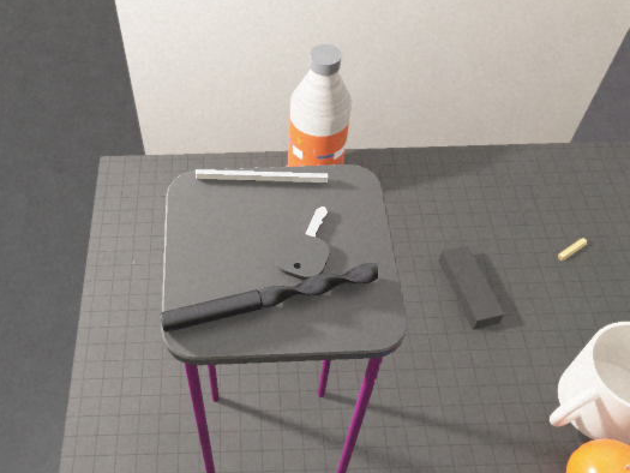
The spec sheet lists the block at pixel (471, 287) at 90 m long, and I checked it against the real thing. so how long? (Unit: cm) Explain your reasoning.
90 m can't be right, so I'll go by the picture.
Distance from the camera ~ 71.4 cm
Edges: (452, 249), (489, 324)
Apparent span = sqrt((489 - 452)**2 + (324 - 249)**2) = 84 px
Focal length ~ 690 px
Real span = distance from the camera * apparent span / focal length = 71.4 * 84 / 690 = 8.7 cm
